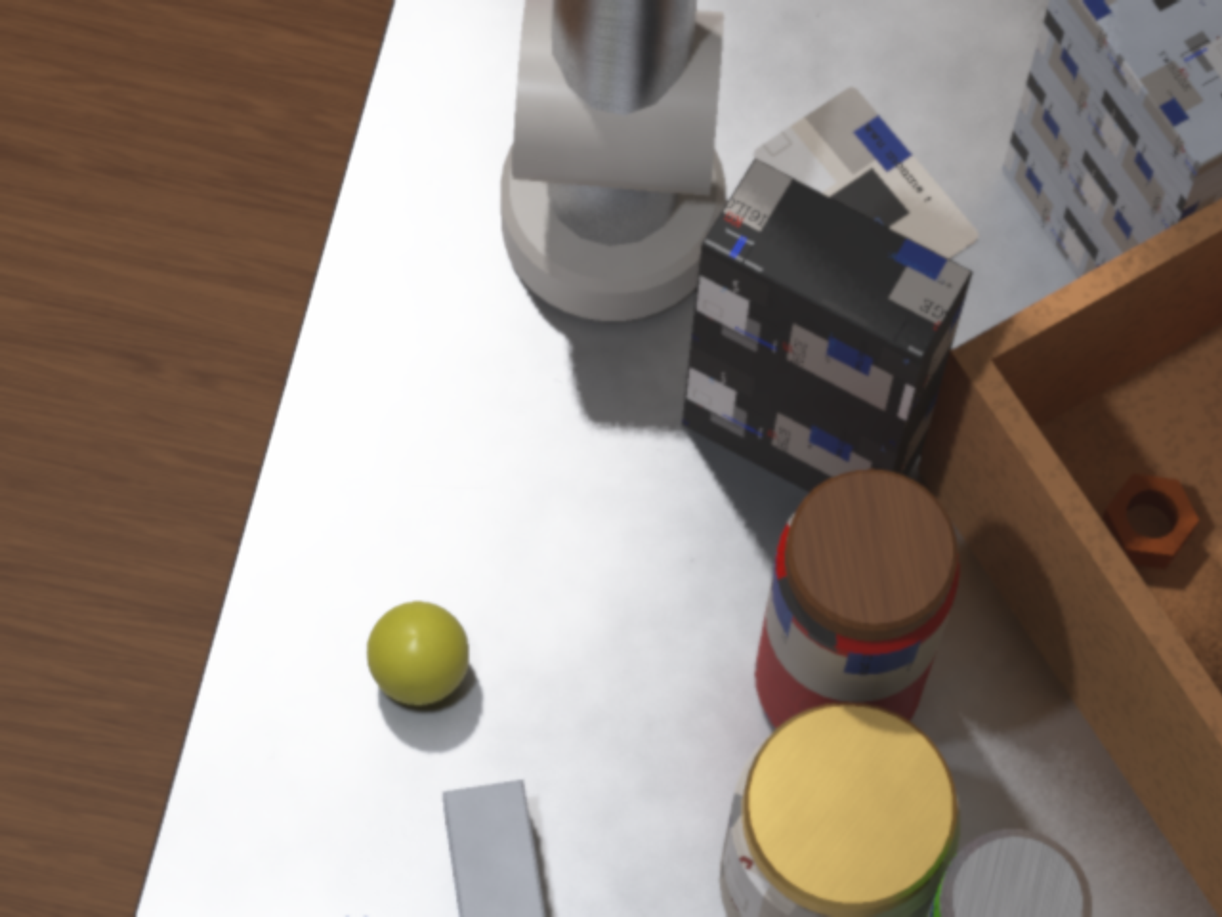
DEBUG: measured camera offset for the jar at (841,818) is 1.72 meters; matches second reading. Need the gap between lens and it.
1.72 meters
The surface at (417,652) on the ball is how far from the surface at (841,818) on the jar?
0.26 meters
